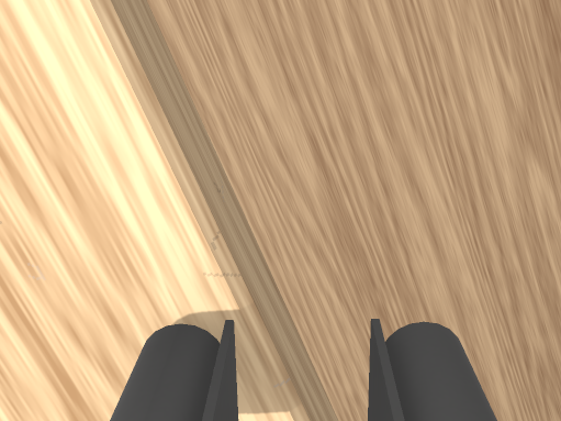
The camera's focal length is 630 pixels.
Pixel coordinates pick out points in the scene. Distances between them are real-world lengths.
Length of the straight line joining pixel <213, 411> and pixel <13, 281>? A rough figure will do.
0.04 m.
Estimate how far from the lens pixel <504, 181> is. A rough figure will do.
0.77 m.
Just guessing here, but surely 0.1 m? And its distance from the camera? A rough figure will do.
0.77 m.
